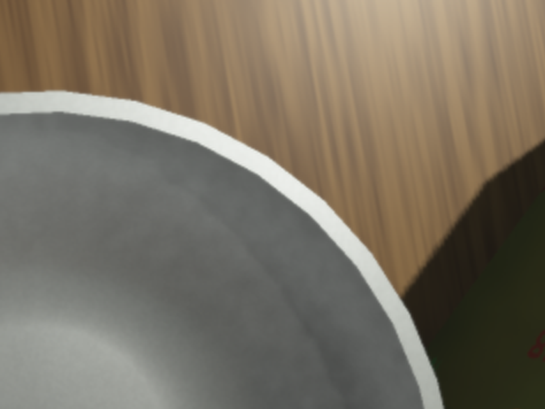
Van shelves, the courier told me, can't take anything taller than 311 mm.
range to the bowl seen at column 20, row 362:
174 mm.
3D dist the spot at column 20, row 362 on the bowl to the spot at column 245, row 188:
50 mm.
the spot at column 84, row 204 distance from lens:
169 mm.
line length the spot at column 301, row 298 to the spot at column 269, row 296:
6 mm.
